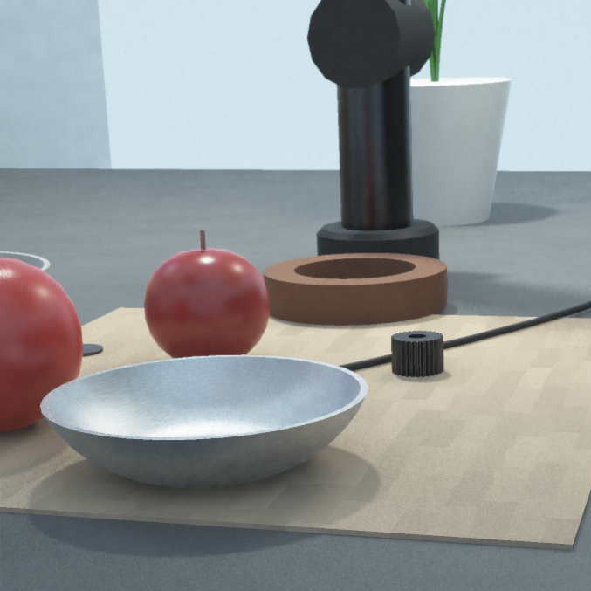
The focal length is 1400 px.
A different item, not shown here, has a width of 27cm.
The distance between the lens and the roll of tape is 81.8cm.
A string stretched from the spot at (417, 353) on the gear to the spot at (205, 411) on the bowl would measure 13.2cm.
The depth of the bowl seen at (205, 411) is 61.3cm.
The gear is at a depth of 69.6cm.
